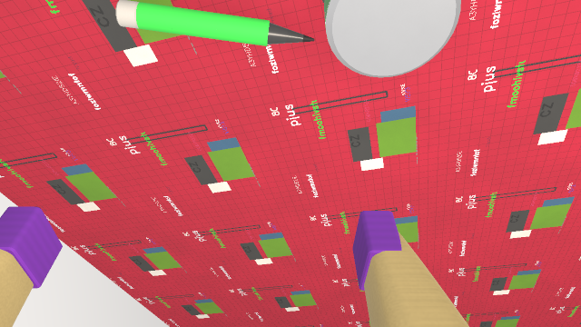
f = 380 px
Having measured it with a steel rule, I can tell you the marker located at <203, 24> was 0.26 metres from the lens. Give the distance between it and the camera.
0.26 metres.

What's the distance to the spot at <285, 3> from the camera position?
0.26 metres.

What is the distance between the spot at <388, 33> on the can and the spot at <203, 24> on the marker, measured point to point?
0.12 metres.

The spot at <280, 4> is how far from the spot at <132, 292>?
0.53 metres.

